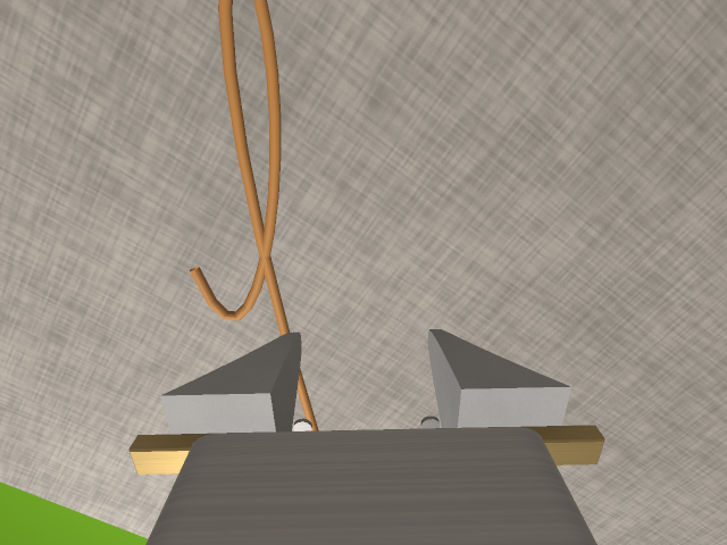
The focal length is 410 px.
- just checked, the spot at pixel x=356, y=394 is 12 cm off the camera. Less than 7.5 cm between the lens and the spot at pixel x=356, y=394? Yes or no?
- No.
